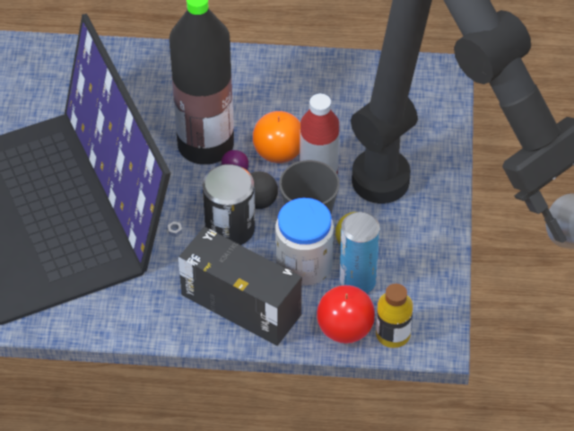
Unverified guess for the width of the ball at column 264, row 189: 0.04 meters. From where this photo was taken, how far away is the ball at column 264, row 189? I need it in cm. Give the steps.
Actual span ≈ 3.6 cm
Edges: (254, 190), (277, 187)
Span in pixels = √((277 - 254)² + (190 - 187)²) = 23 px
Focal length ≈ 1820 px
Distance = focal length · actual span / span in pixels = 1820 · 3.6 / 23 = 284.9 cm
